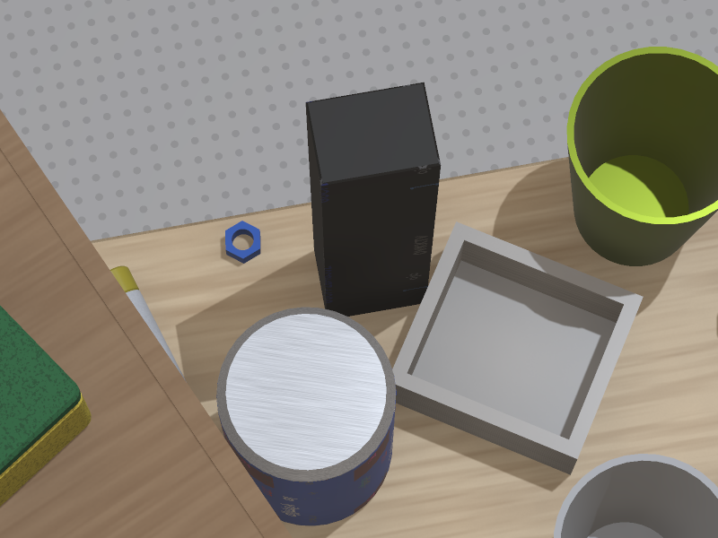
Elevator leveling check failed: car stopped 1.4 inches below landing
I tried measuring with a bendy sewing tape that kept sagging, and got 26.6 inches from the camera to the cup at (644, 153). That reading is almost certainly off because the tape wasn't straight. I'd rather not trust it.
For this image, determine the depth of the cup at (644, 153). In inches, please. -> 44
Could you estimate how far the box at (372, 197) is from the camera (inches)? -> 36.9
